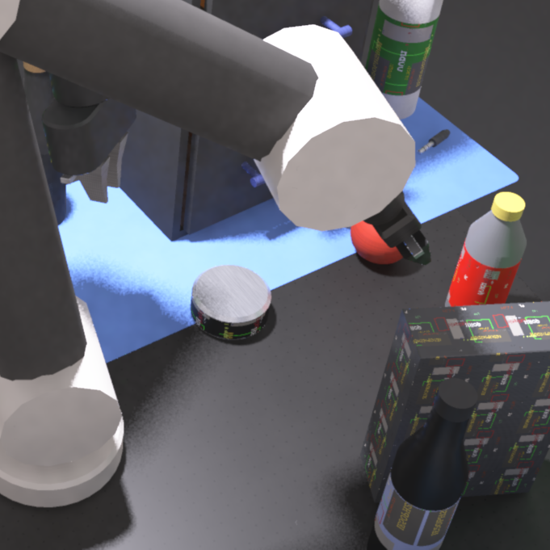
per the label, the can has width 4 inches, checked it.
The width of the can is 4 inches.
